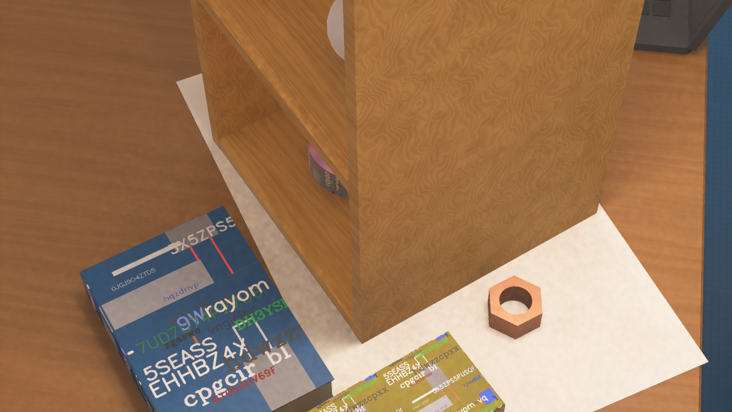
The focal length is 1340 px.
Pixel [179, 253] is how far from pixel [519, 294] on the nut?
26 cm
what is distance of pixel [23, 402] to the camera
98.5 cm
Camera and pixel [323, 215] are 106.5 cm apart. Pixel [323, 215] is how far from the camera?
106.5 cm
